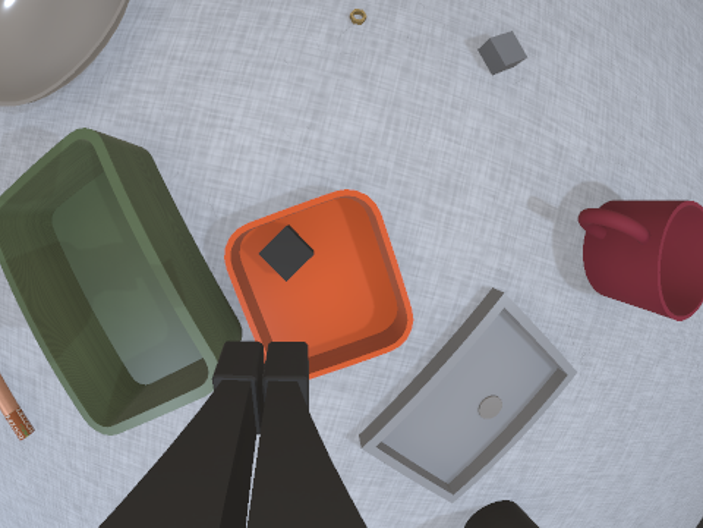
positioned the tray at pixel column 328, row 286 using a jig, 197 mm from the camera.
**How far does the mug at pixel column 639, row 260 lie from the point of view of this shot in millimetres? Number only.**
163

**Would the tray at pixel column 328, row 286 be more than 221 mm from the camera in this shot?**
nope

